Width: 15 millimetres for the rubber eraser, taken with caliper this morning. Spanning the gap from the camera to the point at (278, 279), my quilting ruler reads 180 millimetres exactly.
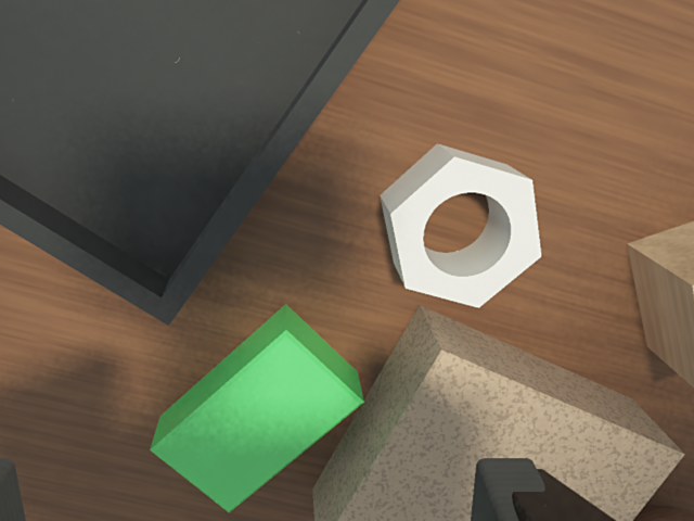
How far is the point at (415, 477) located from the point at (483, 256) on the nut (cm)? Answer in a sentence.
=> The direct distance between the point at (483, 256) on the nut and the point at (415, 477) works out to 6 cm.
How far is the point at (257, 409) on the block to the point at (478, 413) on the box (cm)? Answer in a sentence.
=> Going straight from the point at (257, 409) on the block to the point at (478, 413) on the box covers 5.7 cm.
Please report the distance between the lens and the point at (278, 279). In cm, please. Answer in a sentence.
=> The camera is separated from the point at (278, 279) by 18 cm.
